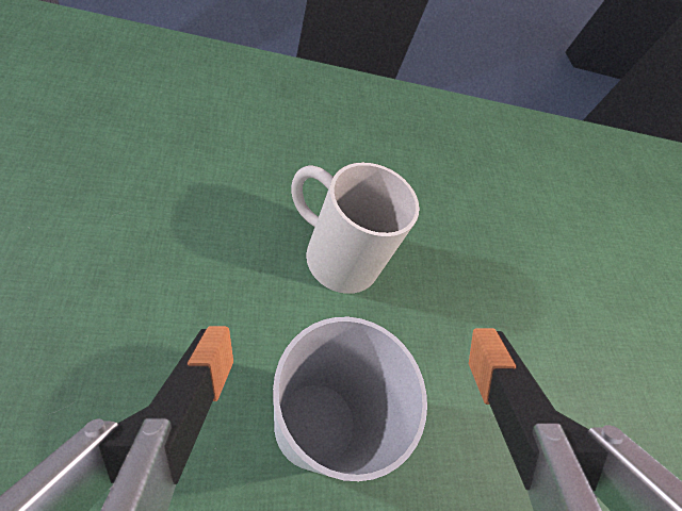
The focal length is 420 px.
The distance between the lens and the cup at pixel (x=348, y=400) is 31.7 centimeters.
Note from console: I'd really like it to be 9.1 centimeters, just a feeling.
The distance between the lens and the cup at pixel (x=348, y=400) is 31.7 centimeters.
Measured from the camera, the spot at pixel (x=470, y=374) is 36.7 centimeters away.
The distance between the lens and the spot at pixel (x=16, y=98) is 39.5 centimeters.
